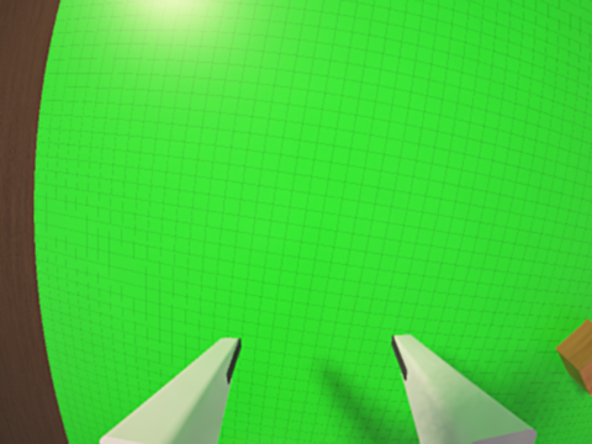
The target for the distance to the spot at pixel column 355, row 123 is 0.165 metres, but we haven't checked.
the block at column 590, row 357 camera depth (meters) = 0.179
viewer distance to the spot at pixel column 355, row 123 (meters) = 0.191
